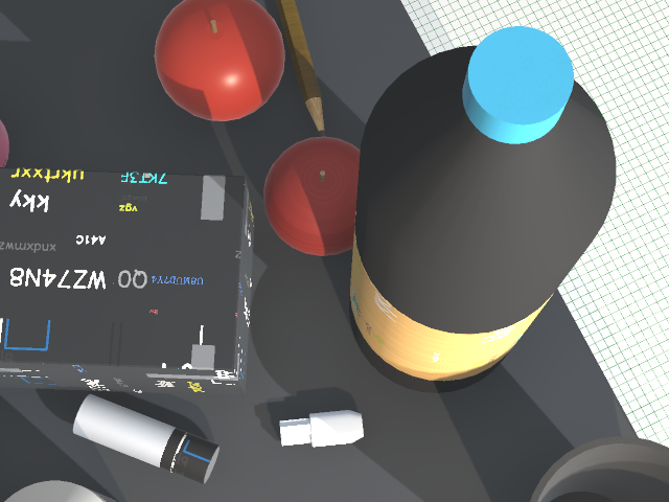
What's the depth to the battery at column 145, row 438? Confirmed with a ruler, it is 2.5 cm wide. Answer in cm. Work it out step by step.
Physical span = 2.5 cm, as given
Endpoints: (137, 459), (153, 419)
Span in the image = sqrt((153 - 137)^2 + (459 - 419)^2) = 43 px
Focal length: about 1290 px
Distance from the camera = focal length * physical span / span in the image = 1290 * 2.5 / 43 = 75.0 cm
